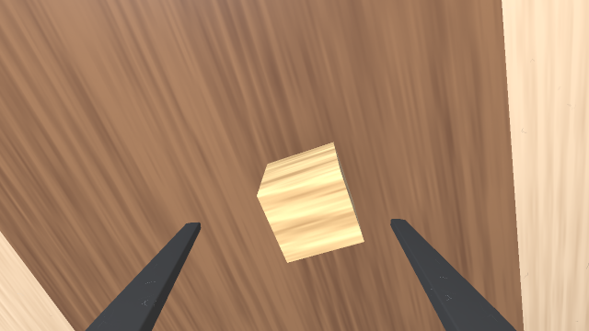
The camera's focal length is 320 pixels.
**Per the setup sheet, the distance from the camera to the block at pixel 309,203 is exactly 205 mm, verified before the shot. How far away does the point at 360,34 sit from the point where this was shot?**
218 mm

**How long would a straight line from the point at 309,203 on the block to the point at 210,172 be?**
98 mm

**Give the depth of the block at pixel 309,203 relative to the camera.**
205 mm

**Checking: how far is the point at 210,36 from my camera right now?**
222 mm

